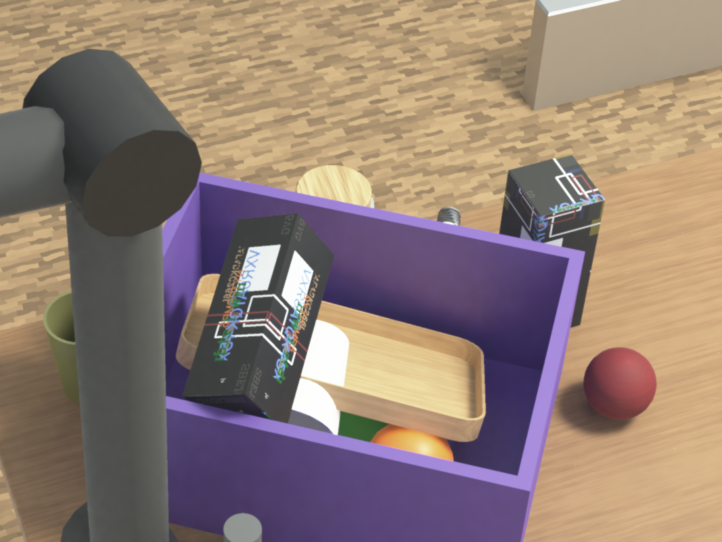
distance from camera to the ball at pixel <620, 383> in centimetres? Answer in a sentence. Along the camera's viewing axis, the ball at pixel <620, 383> is 171 centimeters out.
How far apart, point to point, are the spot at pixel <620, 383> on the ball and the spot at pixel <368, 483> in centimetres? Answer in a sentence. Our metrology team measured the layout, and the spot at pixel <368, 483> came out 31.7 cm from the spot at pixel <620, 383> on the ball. Measured in 3D, the distance from the spot at pixel <620, 383> on the ball to the spot at pixel <368, 483> is 31.7 centimeters.
